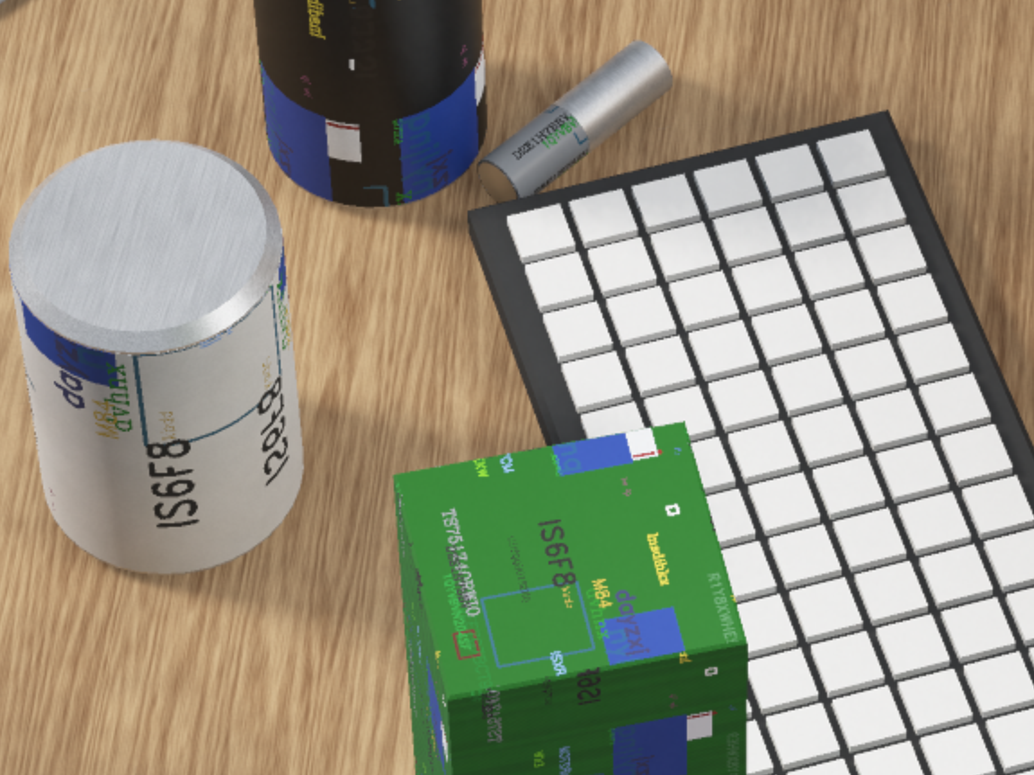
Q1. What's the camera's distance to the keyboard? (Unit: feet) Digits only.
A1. 5.3

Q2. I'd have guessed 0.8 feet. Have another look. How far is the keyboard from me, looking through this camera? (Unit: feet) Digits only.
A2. 5.3

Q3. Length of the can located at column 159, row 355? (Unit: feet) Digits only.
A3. 0.4

